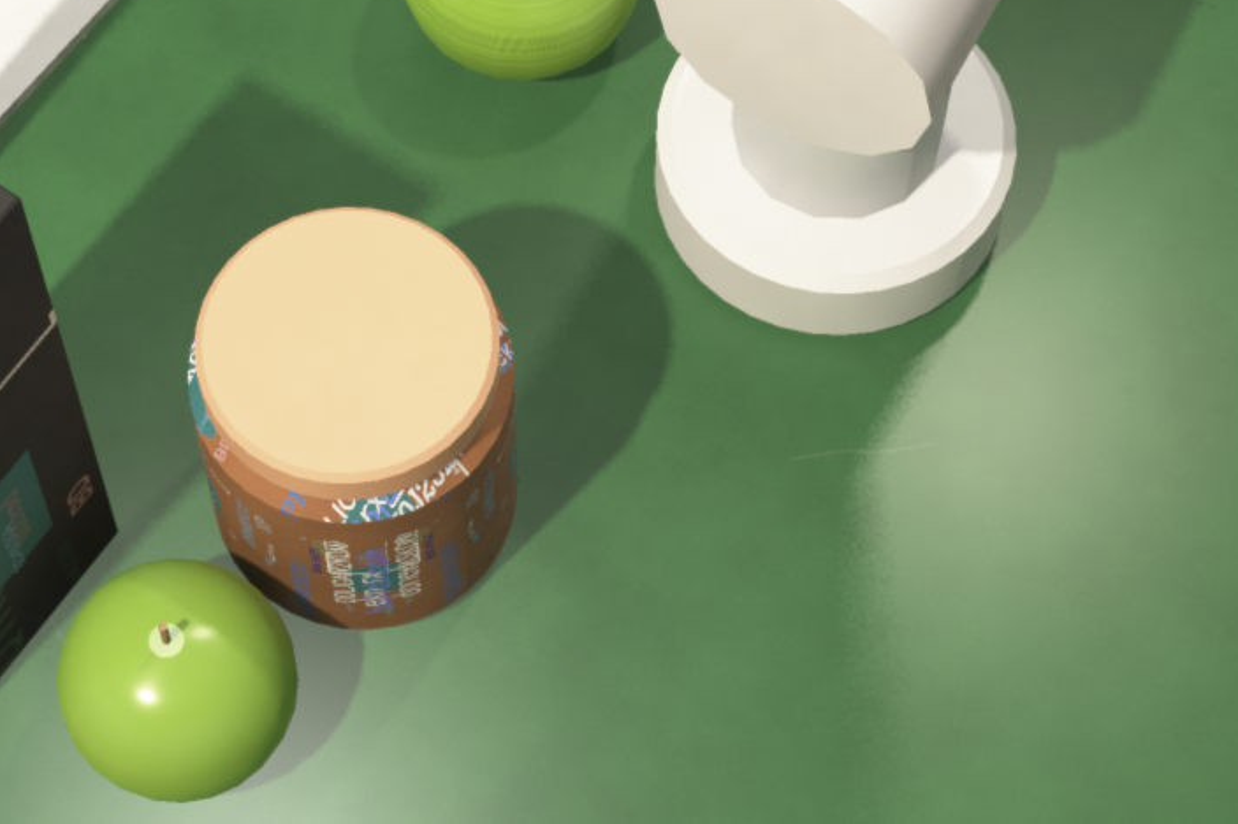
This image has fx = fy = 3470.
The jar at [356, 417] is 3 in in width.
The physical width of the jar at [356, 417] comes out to 3 in.
